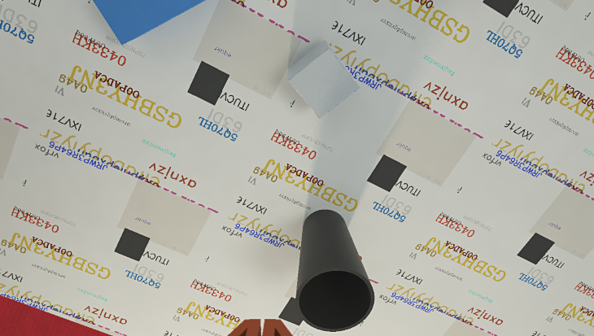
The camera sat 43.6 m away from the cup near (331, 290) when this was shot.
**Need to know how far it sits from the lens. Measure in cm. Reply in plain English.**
It looks closer to 43.6 centimetres, so I'd double-check that 43.6 m.

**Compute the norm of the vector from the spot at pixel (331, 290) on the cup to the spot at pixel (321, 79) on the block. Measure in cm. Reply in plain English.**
Approximately 19.5 centimetres.

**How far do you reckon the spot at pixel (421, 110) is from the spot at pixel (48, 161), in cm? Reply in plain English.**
The distance is about 36.1 centimetres.

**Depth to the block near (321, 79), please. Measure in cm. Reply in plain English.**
Its depth is about 38.2 centimetres.

